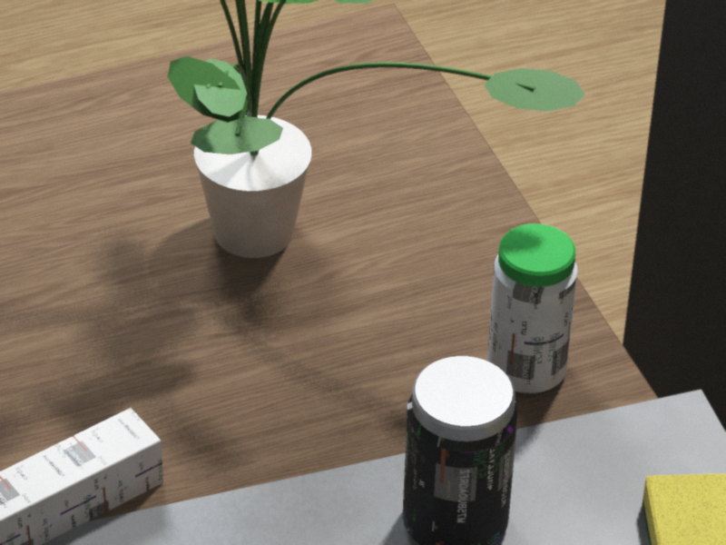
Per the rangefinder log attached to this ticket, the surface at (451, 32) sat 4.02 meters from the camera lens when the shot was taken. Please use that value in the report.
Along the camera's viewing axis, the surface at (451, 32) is 4.02 meters out.
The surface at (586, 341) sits 2.34 meters from the camera.
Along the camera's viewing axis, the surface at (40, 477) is 2.13 meters out.
